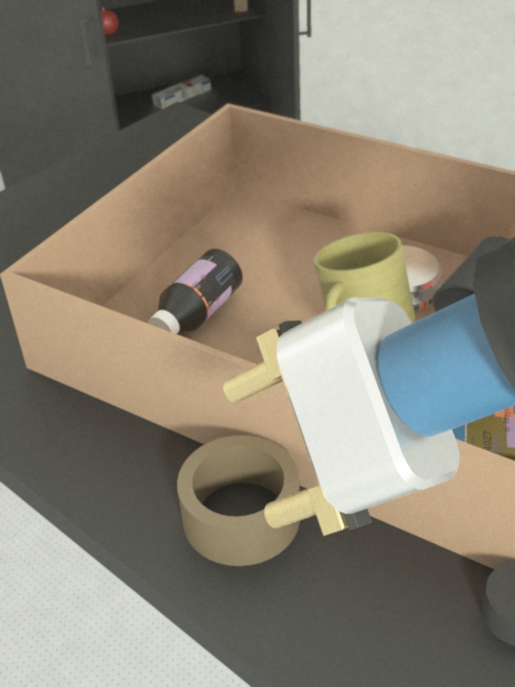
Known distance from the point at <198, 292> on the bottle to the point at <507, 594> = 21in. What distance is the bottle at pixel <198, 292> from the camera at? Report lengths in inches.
45.3in
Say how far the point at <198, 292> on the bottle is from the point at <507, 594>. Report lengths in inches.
21in
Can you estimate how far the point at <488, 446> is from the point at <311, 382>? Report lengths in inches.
20.6in
